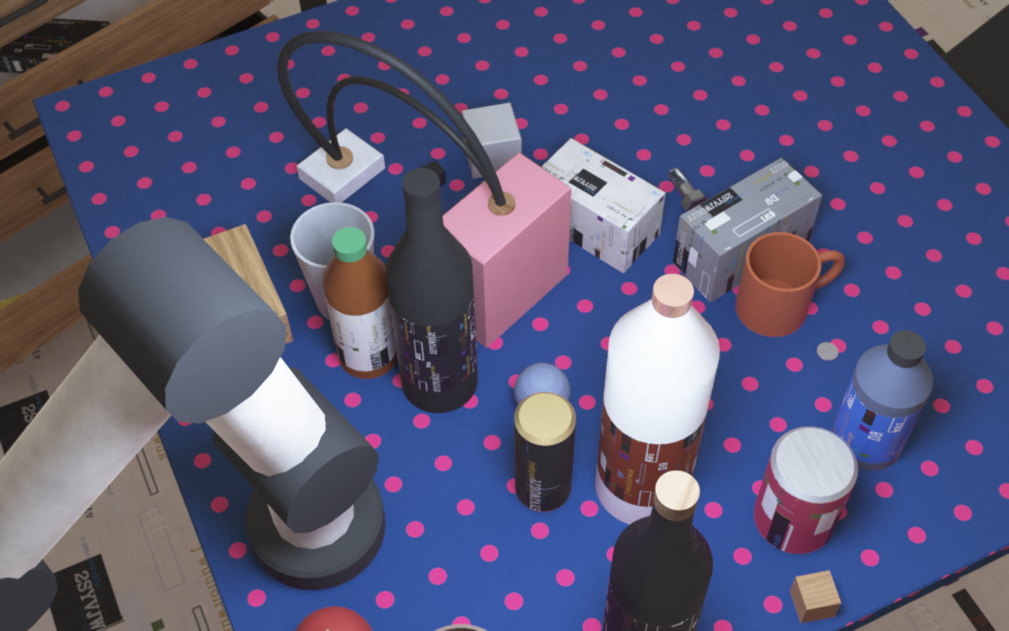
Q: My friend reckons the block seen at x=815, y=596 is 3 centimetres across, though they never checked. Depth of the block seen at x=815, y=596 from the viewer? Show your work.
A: Physical size: about 3.8 cm
Edges: (793, 601), (836, 592)
Size in the image = sqrt((836 - 793)^2 + (601 - 592)^2) = 44 px
Focal length: about 1330 px
Distance from the camera = focal length * physical size / size in the image = 1330 * 3.8 / 44 = 114.9 cm
